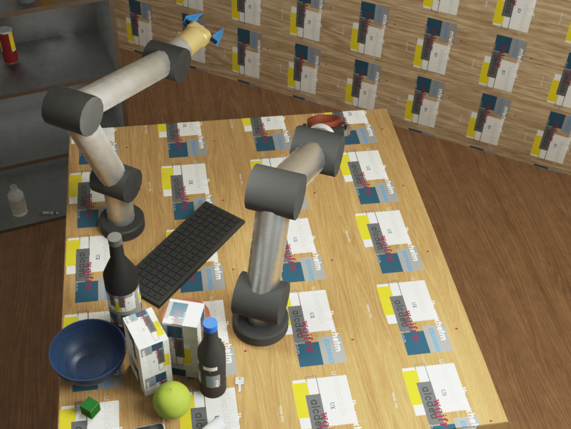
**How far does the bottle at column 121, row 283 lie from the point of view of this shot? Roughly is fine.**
6 ft.

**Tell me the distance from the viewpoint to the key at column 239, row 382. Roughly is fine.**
6 ft.

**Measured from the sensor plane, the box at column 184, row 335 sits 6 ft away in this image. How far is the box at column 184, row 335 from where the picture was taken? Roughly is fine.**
6 ft.

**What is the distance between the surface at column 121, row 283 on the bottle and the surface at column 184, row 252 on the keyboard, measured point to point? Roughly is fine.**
1 ft.

